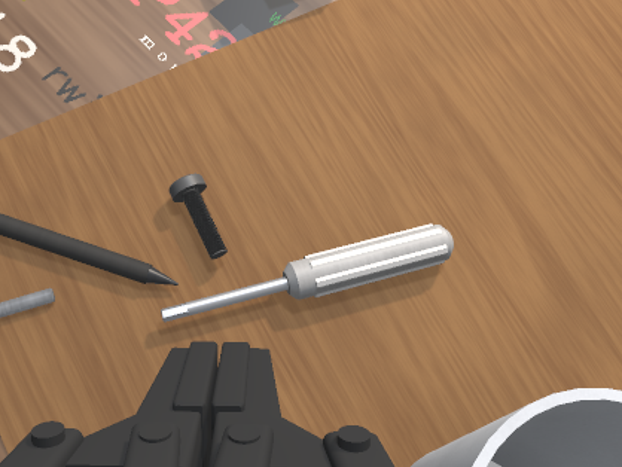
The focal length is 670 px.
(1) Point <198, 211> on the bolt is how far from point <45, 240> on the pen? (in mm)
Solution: 61 mm.
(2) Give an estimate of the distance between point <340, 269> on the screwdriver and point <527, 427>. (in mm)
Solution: 88 mm.
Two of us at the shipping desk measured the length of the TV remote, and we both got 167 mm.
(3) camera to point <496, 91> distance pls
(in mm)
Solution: 328 mm.
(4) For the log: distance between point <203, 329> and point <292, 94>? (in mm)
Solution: 115 mm.
